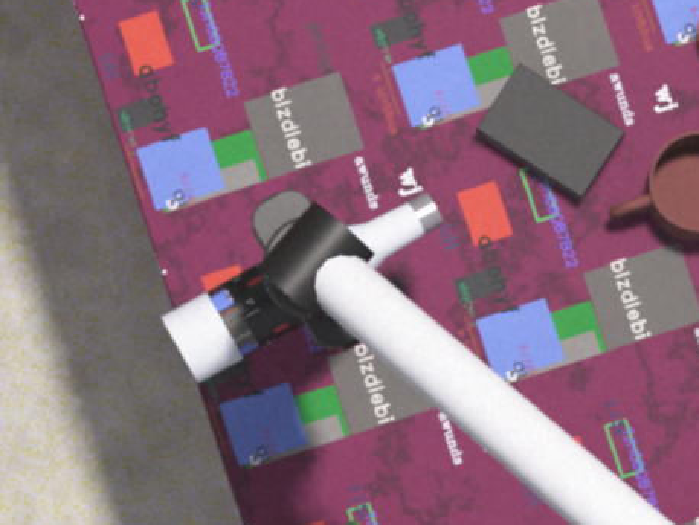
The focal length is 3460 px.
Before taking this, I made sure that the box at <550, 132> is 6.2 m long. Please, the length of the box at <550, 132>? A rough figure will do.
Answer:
Roughly 0.1 m. The 6.2 m figure must have the wrong number or unit.
